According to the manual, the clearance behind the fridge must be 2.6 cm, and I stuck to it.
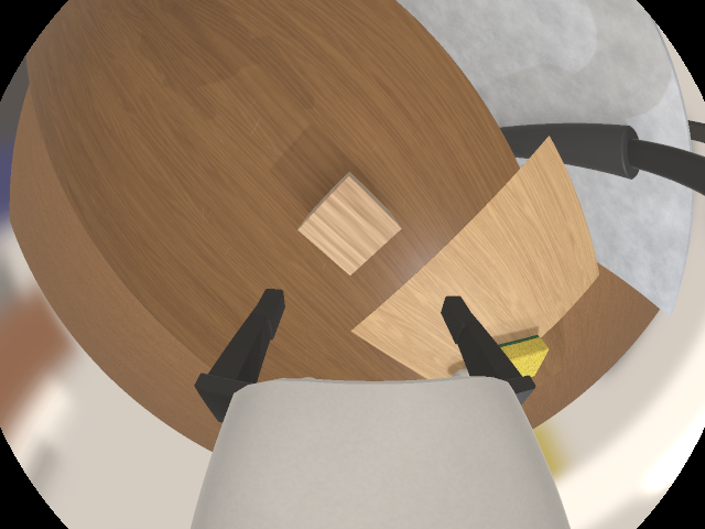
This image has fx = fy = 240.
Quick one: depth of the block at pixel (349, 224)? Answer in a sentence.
It's 18.5 cm away.
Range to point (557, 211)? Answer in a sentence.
I'd estimate 23.2 cm.
